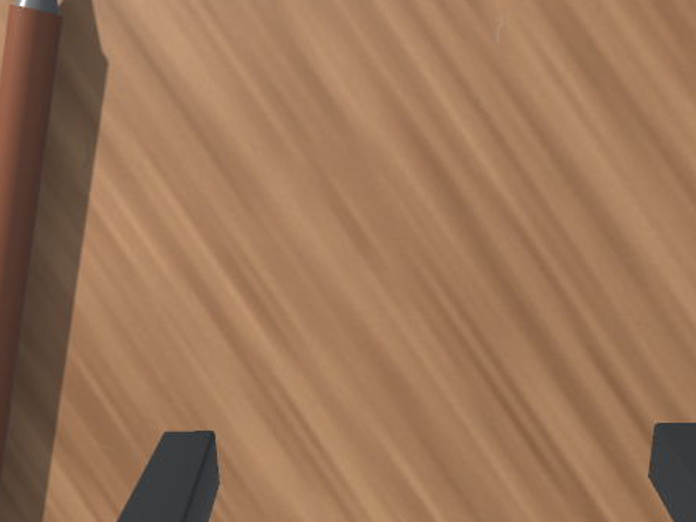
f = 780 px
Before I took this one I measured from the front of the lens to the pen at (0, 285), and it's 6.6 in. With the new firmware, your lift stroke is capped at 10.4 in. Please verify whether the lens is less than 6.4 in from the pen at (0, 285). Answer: No.
